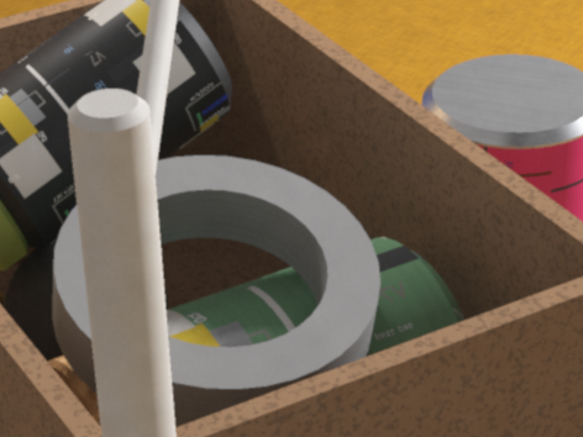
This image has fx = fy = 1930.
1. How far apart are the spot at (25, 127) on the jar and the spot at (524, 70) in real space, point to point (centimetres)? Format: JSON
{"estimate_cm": 20.5}
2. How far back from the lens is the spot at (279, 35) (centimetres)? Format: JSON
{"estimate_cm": 81.5}
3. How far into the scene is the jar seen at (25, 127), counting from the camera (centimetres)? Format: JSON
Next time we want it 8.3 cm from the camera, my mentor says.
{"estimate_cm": 73}
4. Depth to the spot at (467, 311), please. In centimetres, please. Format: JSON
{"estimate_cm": 74.1}
